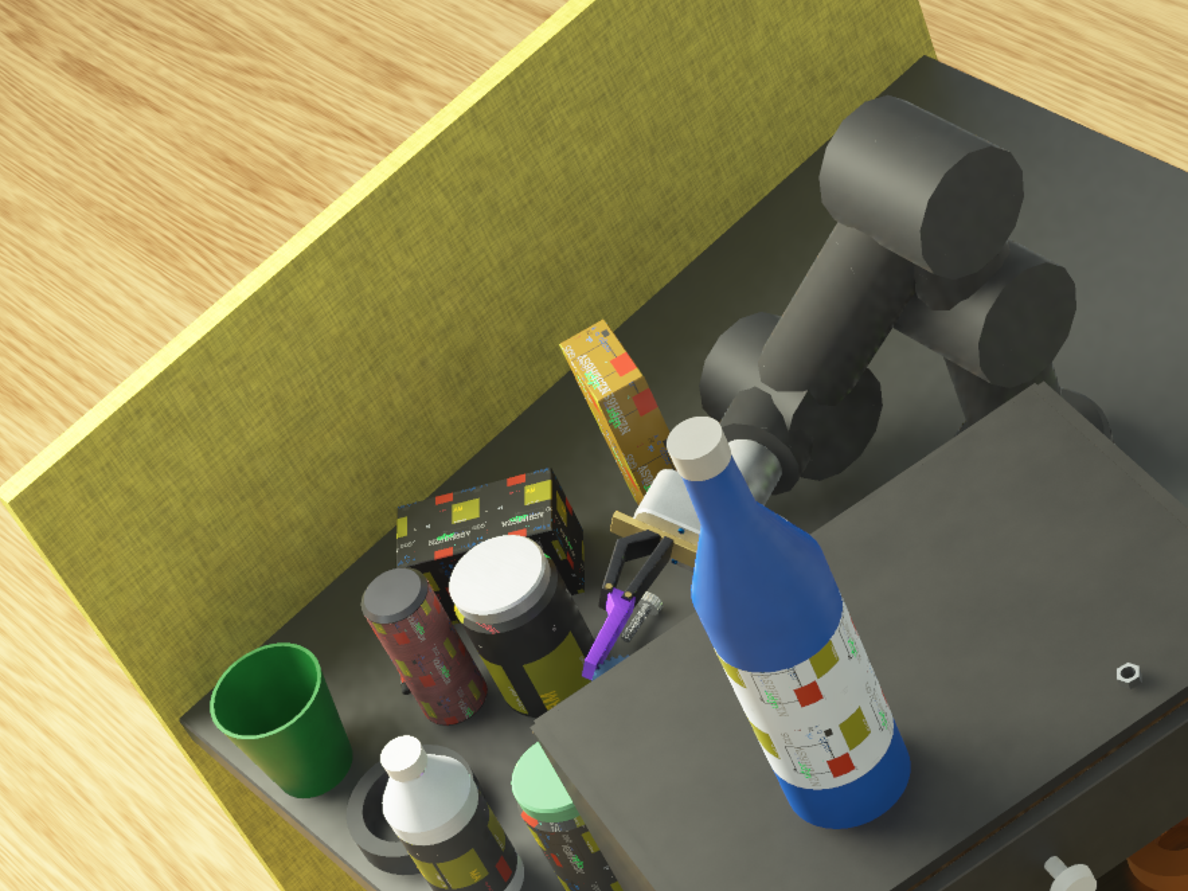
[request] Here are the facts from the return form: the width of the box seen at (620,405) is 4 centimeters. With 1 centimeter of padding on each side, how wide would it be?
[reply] It works out to 6 centimeters.
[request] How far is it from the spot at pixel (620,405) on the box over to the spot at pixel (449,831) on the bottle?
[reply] Straight line: 32 centimeters.
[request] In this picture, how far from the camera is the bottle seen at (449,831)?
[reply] 194 centimeters.
